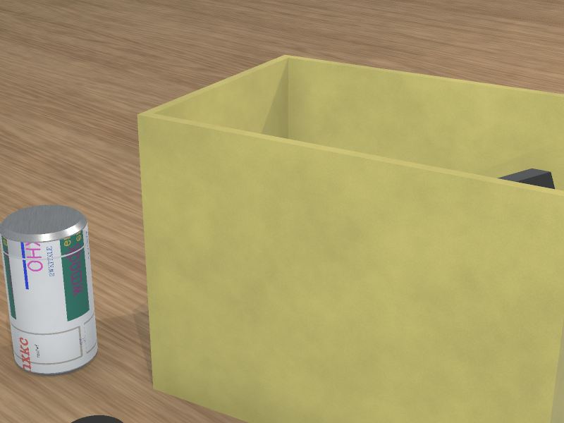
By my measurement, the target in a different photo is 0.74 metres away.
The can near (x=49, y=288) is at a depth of 0.73 metres.
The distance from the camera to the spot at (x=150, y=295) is 0.71 metres.
